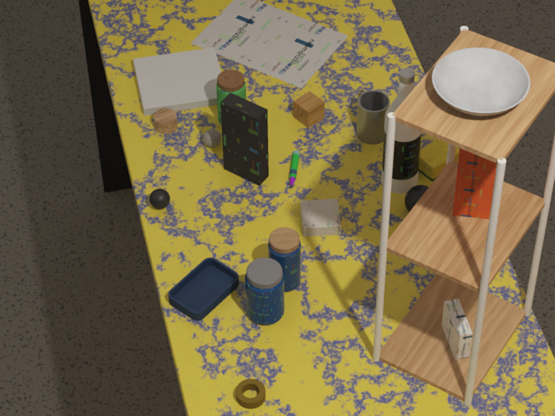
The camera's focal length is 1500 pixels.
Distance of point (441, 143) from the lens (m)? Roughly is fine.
3.2
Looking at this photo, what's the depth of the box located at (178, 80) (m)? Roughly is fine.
3.3
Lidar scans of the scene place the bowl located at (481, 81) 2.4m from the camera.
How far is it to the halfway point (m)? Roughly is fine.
1.2
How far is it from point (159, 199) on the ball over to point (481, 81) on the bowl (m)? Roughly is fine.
0.9
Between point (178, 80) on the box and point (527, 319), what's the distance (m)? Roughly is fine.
1
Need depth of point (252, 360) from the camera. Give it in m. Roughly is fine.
2.8
